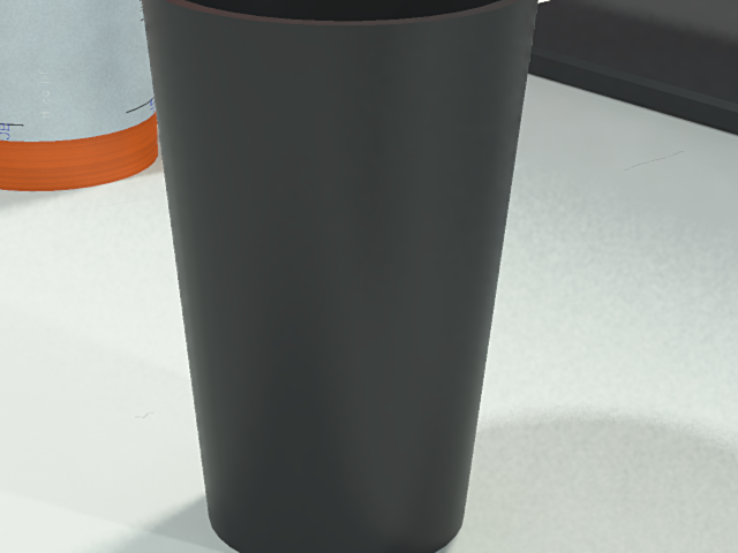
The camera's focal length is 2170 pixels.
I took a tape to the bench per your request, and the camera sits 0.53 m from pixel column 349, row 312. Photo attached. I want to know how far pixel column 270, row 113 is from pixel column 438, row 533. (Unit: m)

Around 0.132 m.

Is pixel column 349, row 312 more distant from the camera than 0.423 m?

Yep.

